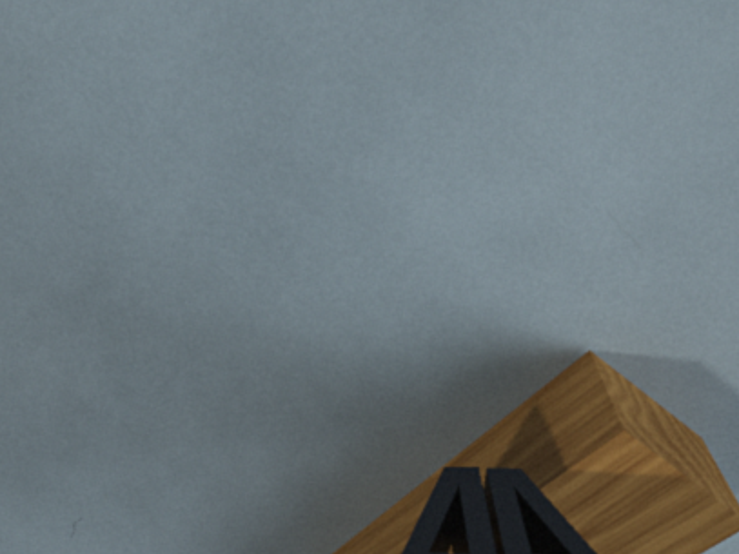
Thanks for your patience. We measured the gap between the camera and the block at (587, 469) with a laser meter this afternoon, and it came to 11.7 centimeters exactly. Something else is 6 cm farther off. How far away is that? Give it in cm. 17.7 cm
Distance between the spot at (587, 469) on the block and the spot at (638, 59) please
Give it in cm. 6.8 cm
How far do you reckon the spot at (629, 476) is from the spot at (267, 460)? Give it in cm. 7.5 cm
